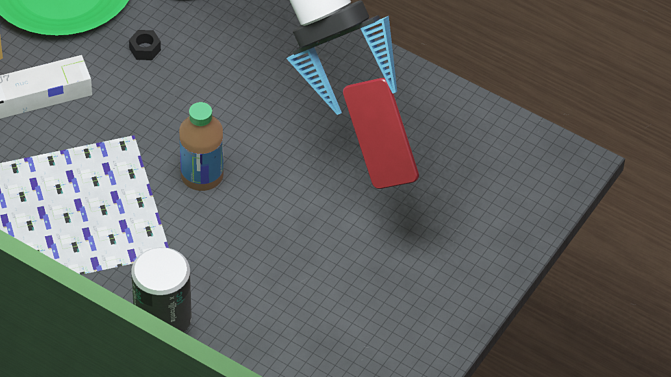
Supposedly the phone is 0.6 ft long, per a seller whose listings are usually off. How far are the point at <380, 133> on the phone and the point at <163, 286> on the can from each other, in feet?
1.1 ft

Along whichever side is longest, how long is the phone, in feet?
0.5 ft

